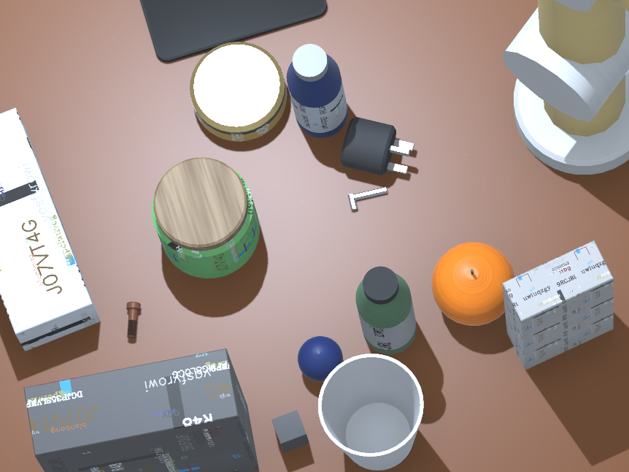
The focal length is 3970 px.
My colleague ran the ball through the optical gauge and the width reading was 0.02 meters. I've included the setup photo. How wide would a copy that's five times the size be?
0.1 meters.
